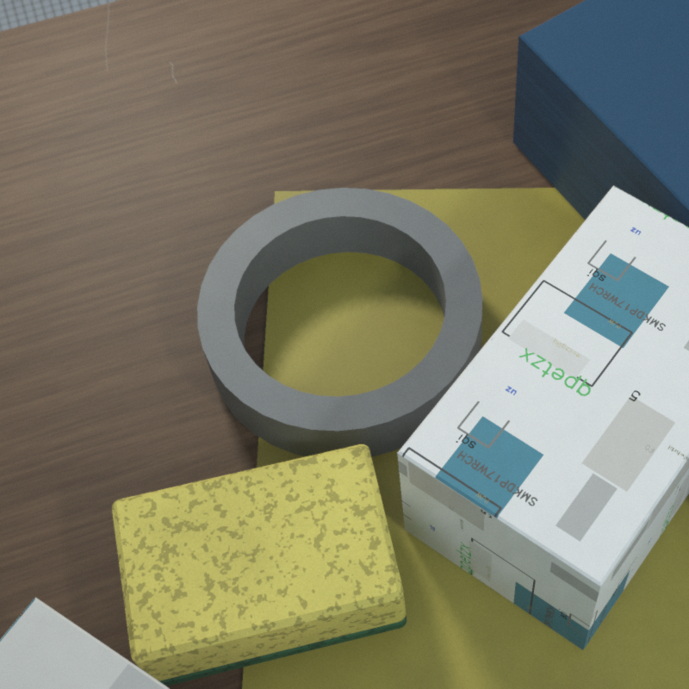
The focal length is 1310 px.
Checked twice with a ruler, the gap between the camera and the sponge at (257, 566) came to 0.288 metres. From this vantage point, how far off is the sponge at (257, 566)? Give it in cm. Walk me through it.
Distance: about 28.8 cm (given)
Answer: 28.8 cm
